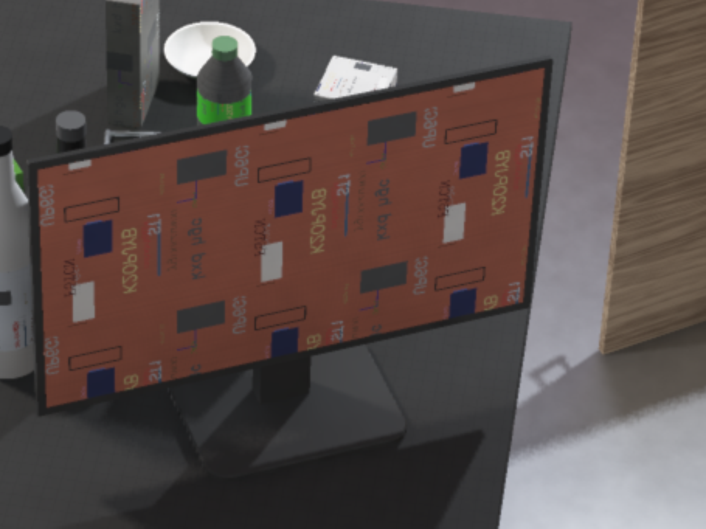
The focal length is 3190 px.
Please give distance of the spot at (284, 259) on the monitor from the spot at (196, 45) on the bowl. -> 0.66 m
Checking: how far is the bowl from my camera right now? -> 3.8 m
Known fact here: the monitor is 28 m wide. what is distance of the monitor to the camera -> 3.19 m
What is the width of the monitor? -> It looks closer to 0.54 m, so I'd double-check that 28 m.
